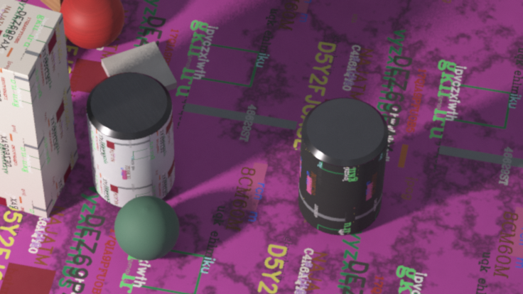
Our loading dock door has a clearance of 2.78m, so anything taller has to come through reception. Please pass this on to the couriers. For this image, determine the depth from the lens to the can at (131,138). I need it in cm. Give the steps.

True span ≈ 11.1 cm
Edges: (125, 72), (137, 196)
Span in the image = √((137 − 125)² + (196 − 72)²) = 125 px
Focal length ≈ 1980 px
Distance = focal length × true span / span in the image = 1980 × 11.1 / 125 = 175.8 cm
